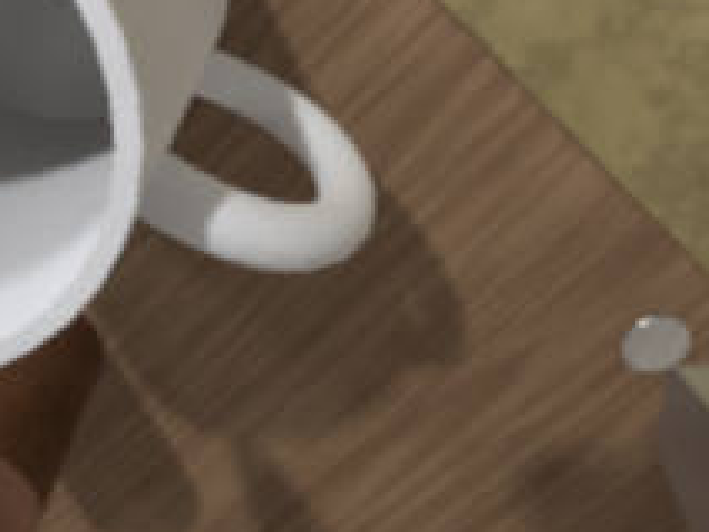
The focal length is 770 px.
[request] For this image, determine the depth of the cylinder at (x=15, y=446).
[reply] 16.7 centimeters.
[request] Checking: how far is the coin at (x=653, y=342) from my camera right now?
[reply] It's about 22.1 centimeters away.
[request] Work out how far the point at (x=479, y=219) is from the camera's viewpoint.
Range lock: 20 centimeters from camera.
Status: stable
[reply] I'll go with the given 20 centimeters.
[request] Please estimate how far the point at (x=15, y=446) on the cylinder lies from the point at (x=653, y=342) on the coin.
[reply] It comes to 16.6 centimeters.
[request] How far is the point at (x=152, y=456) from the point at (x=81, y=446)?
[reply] It comes to 2.1 centimeters.
